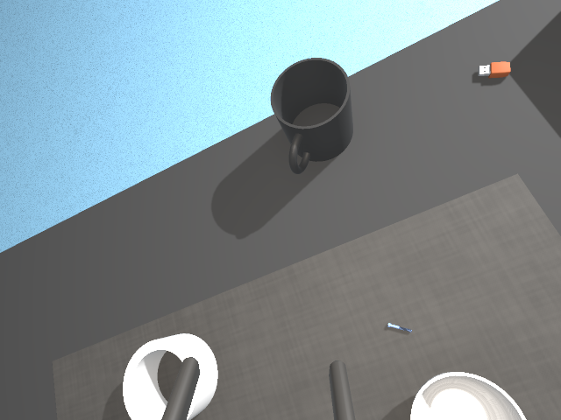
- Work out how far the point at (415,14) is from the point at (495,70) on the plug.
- about 107.9 cm
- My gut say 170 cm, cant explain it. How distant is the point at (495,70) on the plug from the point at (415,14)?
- about 107.9 cm
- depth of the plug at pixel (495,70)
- about 37.8 cm
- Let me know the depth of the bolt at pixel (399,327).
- about 34.3 cm
